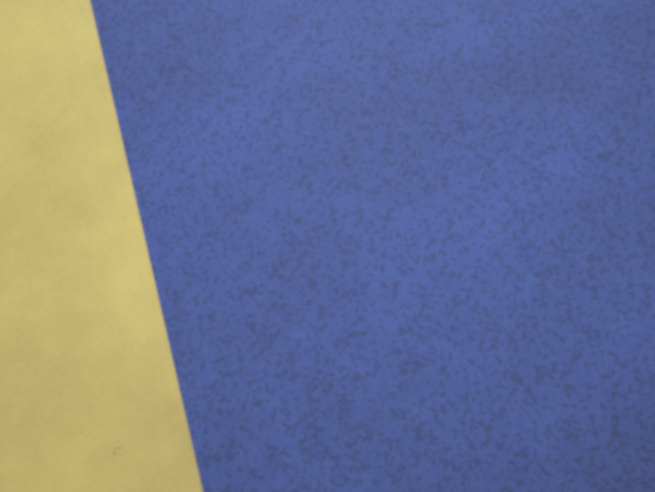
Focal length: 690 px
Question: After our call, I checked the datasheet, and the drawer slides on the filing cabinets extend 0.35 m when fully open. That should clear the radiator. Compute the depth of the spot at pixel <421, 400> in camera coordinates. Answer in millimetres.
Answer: 218mm

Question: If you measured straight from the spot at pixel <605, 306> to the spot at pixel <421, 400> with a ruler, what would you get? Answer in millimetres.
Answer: 68mm

